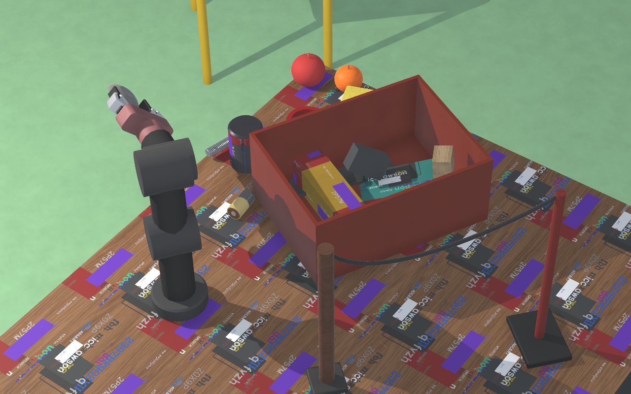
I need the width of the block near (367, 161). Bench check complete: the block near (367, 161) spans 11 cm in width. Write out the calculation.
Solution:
Physical size = 11.0 cm (given)
No estimate is needed, so the answer is 11.0 cm.
